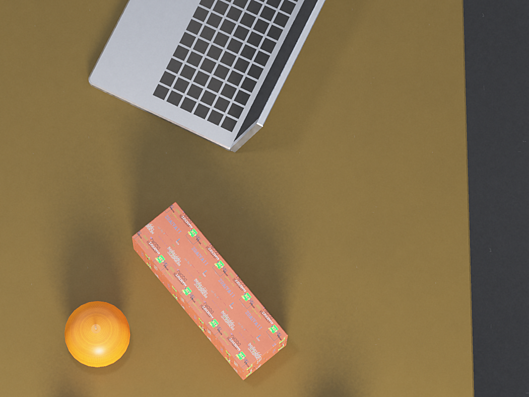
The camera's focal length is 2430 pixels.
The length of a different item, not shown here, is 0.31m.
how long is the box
0.22m
